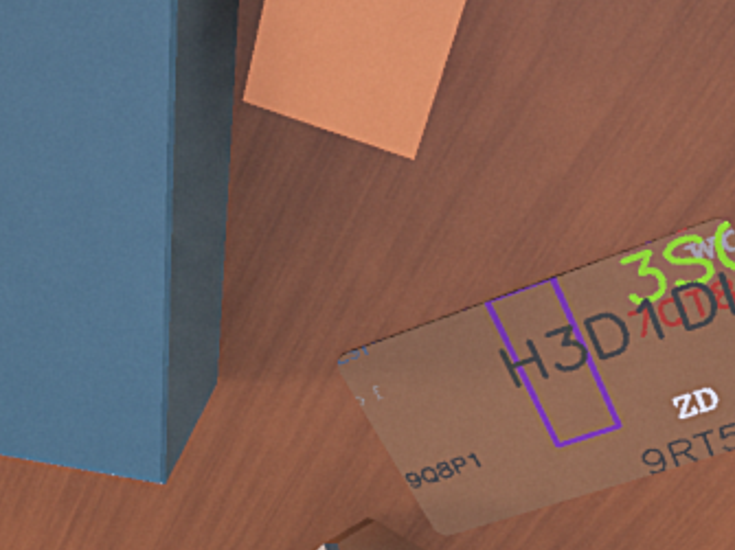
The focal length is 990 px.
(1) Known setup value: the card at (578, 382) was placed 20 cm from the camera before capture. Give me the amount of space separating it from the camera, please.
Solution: 20 cm.
